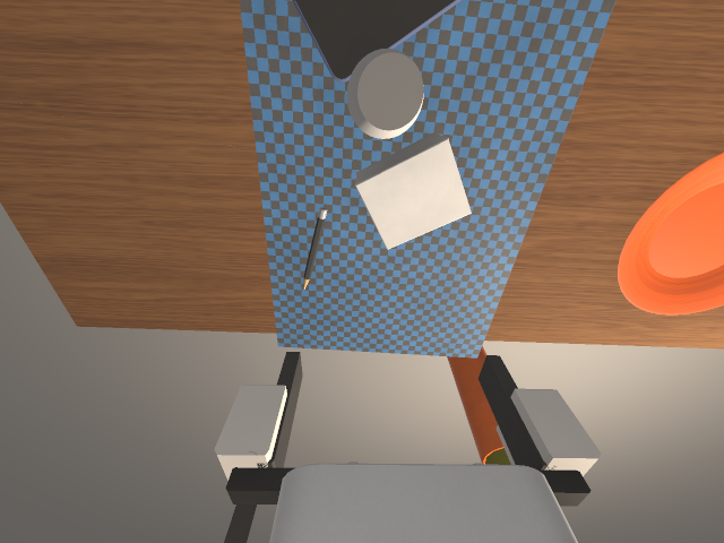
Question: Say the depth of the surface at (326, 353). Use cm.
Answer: 132.8

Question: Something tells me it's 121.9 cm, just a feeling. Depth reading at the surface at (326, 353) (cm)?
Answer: 132.8

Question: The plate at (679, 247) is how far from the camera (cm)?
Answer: 29.9

